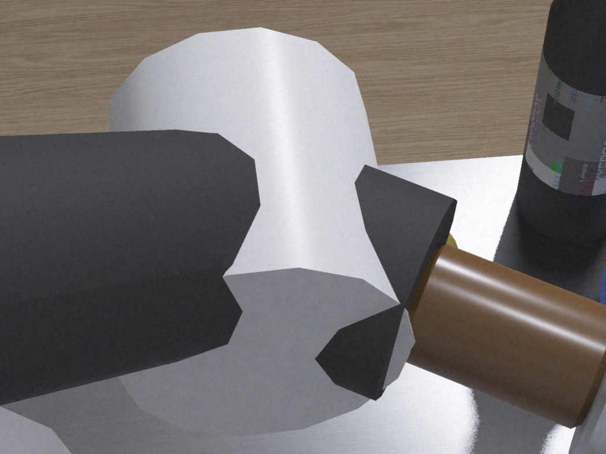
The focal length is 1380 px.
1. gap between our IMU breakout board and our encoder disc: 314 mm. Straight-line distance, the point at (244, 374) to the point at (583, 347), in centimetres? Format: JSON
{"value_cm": 12.4}
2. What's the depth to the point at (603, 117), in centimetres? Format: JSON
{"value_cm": 68.1}
